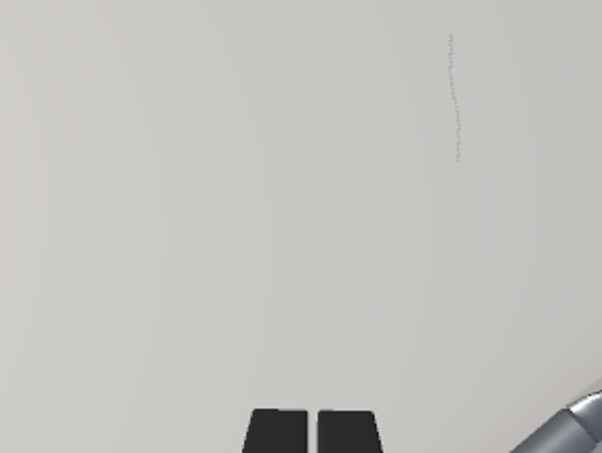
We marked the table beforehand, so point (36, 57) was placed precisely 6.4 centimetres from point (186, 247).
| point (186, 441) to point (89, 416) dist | 2.6 centimetres |
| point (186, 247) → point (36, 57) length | 6.4 centimetres |
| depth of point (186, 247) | 20.3 centimetres |
